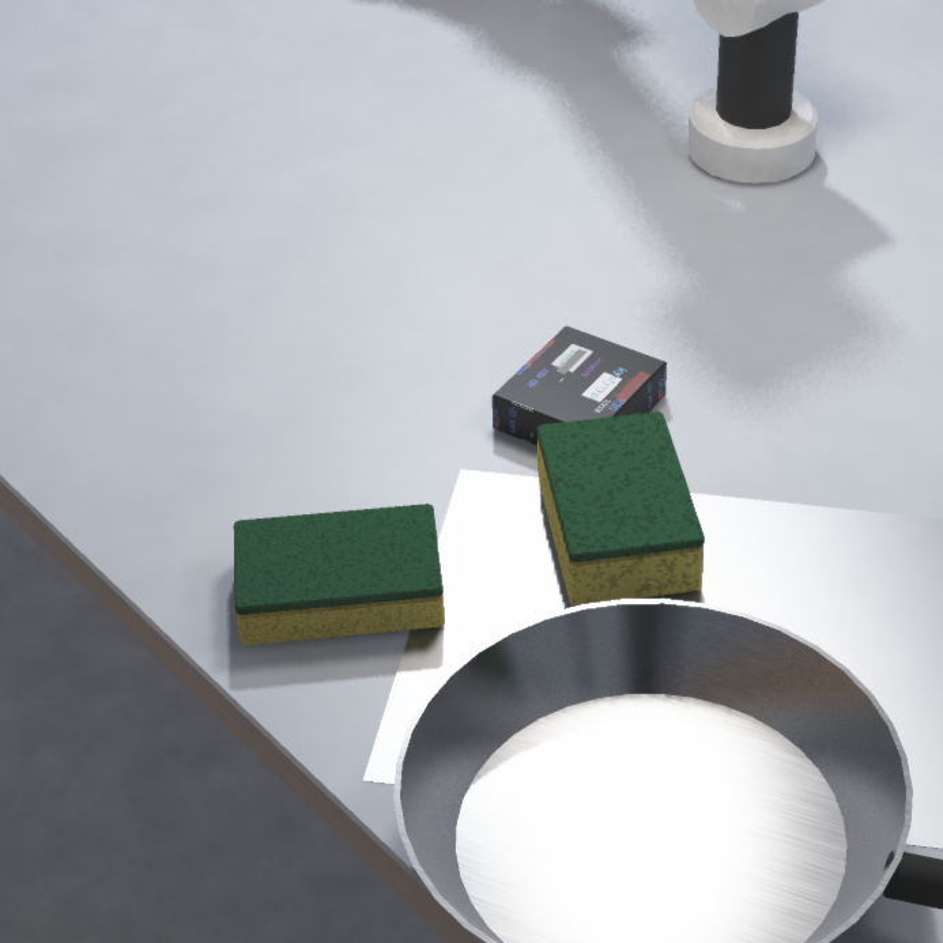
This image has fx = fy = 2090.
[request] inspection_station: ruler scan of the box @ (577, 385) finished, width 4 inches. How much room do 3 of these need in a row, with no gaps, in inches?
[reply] 12 inches
